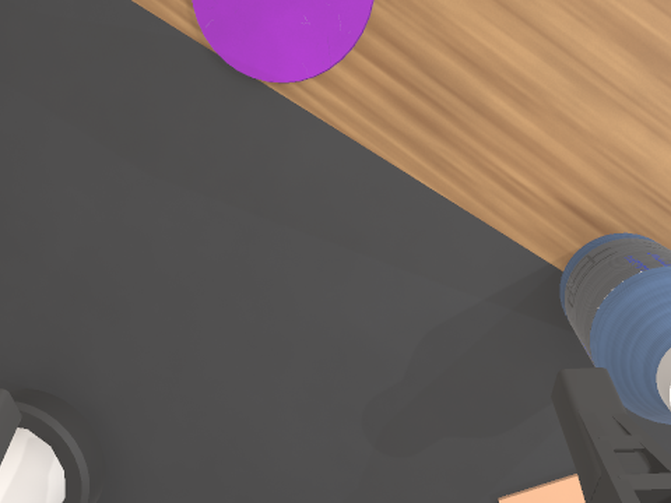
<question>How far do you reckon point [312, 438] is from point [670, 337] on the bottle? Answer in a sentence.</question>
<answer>The distance from point [670, 337] on the bottle to point [312, 438] is 20.6 cm.</answer>
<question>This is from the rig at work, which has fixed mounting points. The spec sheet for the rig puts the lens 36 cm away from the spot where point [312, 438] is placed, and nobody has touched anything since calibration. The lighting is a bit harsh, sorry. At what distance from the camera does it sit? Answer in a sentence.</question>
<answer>Point [312, 438] is at a depth of 36 cm.</answer>
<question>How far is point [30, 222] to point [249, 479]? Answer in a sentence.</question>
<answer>A string stretched from point [30, 222] to point [249, 479] would measure 19.3 cm.</answer>
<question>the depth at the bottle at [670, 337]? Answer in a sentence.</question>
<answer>The distance between the lens and the bottle at [670, 337] is 20.9 cm.</answer>
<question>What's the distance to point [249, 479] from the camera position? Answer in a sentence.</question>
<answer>The camera sees point [249, 479] at a depth of 37.2 cm.</answer>
